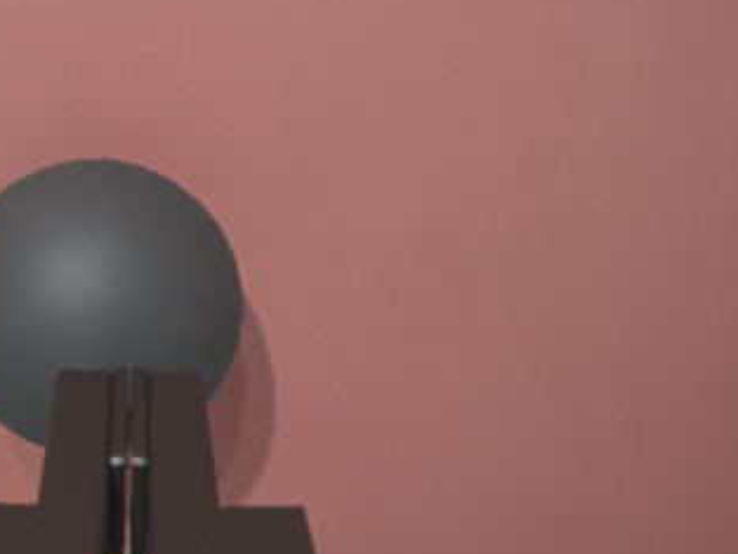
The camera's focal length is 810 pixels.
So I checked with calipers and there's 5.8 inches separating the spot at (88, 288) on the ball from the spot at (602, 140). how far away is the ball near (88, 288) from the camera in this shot 5.5 inches from the camera.
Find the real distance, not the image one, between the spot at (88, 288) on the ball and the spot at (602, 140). 5.8 inches
